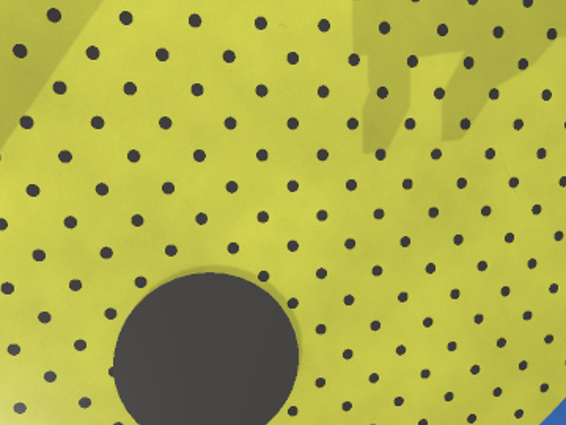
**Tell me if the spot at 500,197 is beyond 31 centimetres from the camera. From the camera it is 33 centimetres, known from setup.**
Yep

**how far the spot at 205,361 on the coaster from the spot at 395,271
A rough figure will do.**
About 12 centimetres

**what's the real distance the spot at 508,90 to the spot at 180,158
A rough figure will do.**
About 19 centimetres

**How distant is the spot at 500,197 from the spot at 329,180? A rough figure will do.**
About 10 centimetres

